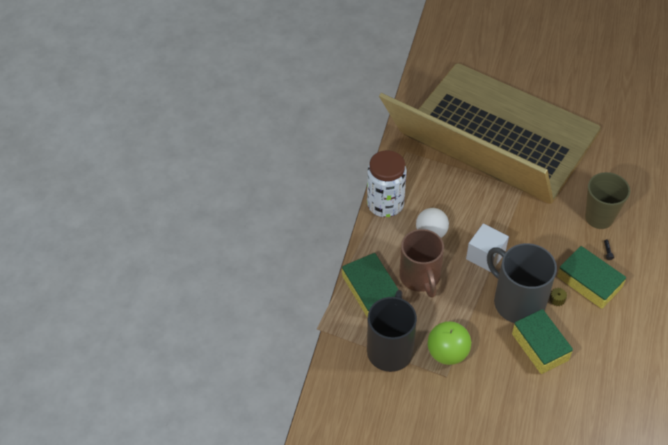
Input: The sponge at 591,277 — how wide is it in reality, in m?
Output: 0.07 metres
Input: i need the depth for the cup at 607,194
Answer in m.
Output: 1.82 metres
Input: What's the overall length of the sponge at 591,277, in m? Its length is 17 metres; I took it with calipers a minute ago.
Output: That 17 metres doesn't fit this picture. I'd estimate 0.1 metres.
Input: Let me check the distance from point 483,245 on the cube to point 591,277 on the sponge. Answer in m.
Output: 0.19 metres
